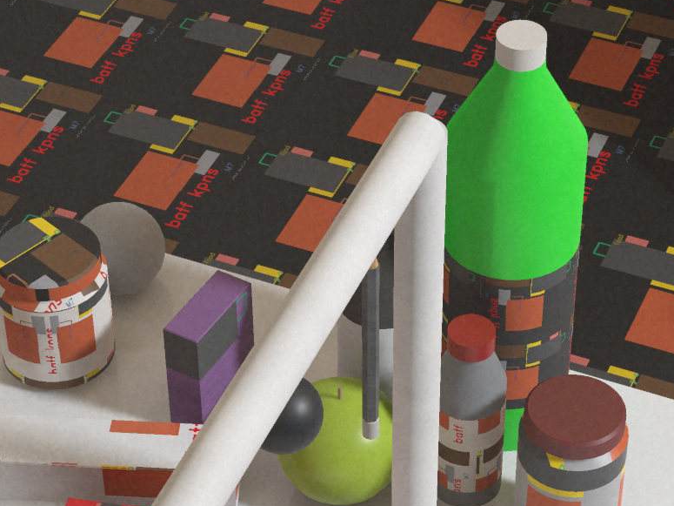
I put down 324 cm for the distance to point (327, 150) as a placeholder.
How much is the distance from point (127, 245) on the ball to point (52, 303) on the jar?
10 cm
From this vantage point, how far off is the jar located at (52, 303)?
152 cm
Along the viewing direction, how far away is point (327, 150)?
311 cm
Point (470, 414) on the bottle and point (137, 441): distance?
22 cm
